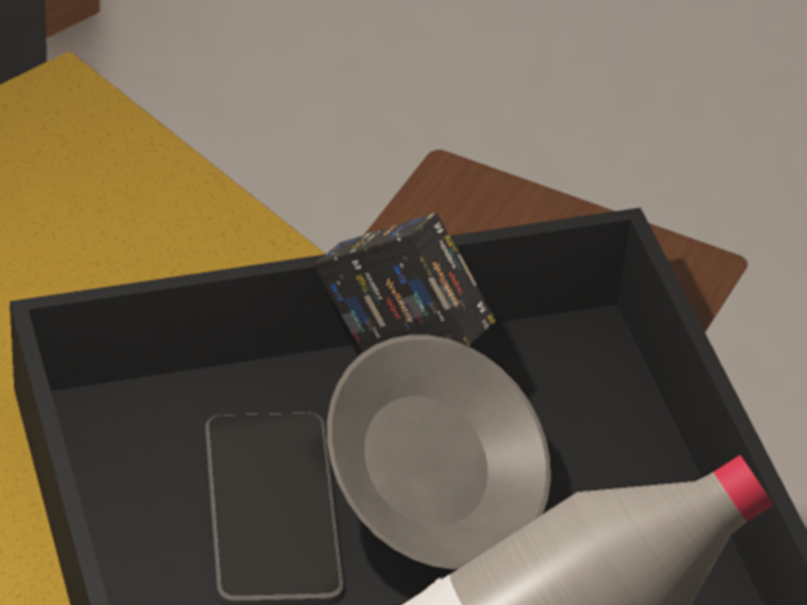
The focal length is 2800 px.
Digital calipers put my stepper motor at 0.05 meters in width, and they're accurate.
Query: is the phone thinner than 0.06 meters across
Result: No
